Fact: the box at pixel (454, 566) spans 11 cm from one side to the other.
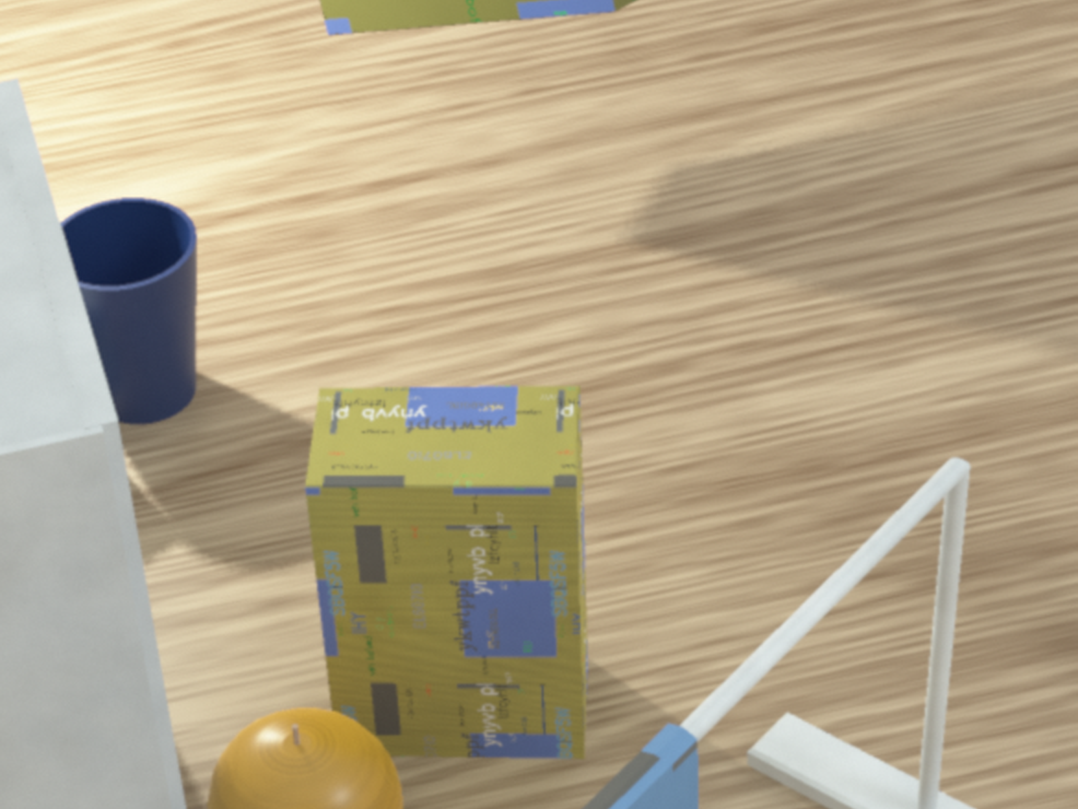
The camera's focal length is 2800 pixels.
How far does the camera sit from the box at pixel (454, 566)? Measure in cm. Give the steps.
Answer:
Physical span ≈ 11.0 cm (your figure)
Edge pixels: (316, 574), (585, 571)
Apparent span = sqrt((585 - 316)^2 + (574 - 571)^2) = 269 px
Distance = focal length * physical span / apparent span = 2800 * 11.0 / 269 = 114.5 cm
